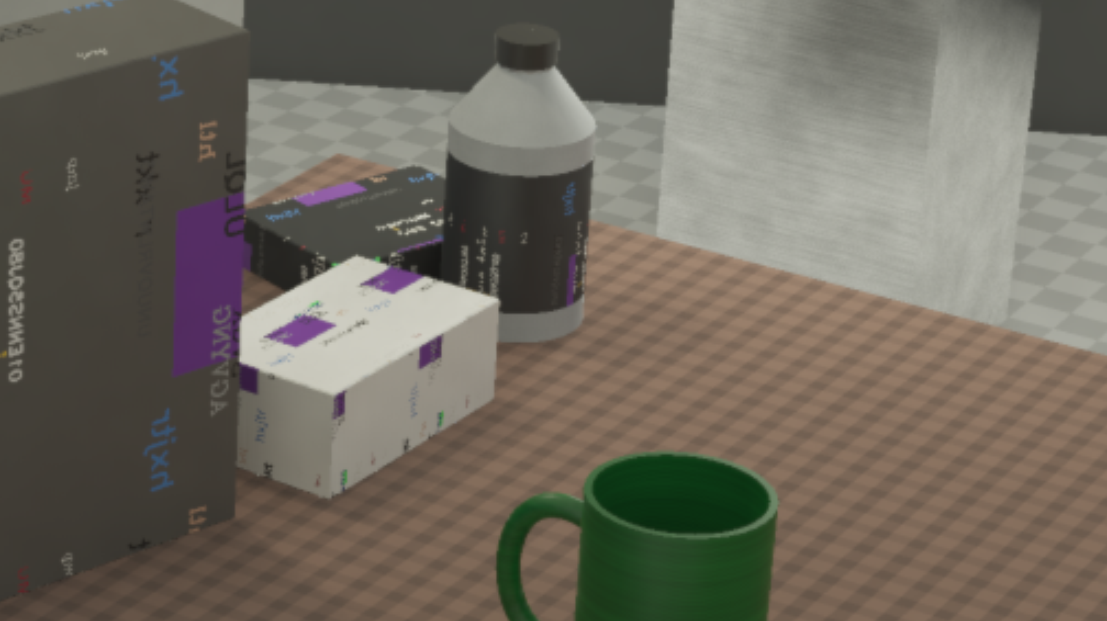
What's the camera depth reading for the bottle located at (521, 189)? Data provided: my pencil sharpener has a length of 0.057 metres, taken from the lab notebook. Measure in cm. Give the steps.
Actual size ≈ 15.3 cm
Edges: (510, 341), (527, 24)
Size in pixels = √((527 − 510)² + (341 − 24)²) = 317 px
Focal length ≈ 3820 px
Distance = focal length × actual size ÷ size in pixels = 3820 × 15.3 ÷ 317 = 184.4 cm
